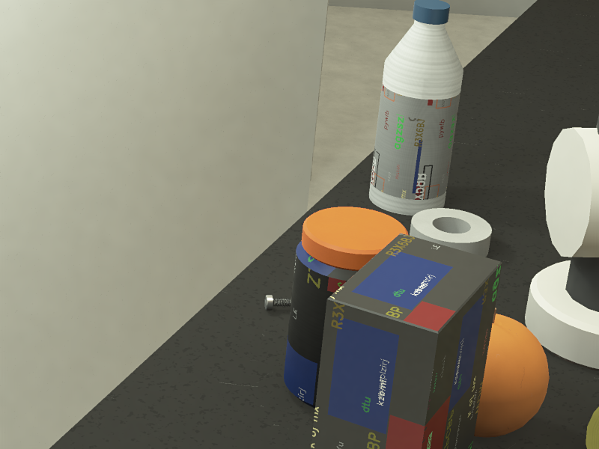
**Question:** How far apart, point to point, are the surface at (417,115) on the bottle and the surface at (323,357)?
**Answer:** about 49.2 centimetres

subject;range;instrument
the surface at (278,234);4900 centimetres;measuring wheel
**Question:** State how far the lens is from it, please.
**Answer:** 4900 centimetres can't be right. It looks like about 225.7 centimetres.

